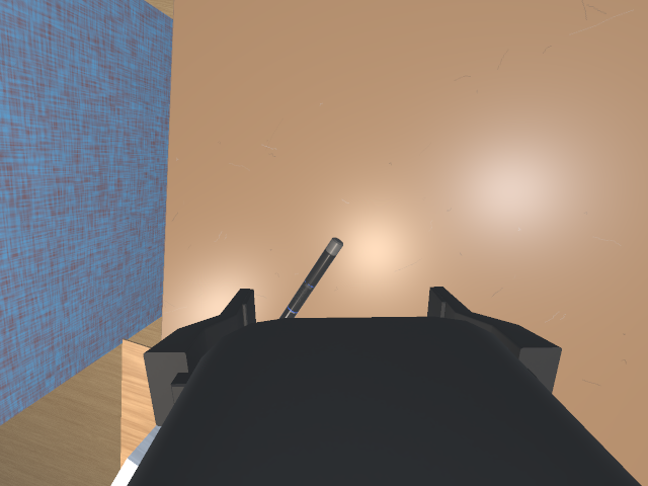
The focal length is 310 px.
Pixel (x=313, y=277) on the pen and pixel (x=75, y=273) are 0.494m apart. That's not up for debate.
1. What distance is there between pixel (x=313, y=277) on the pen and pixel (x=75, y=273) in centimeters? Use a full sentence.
Between pixel (x=313, y=277) on the pen and pixel (x=75, y=273), the distance is 49.4 centimetres.
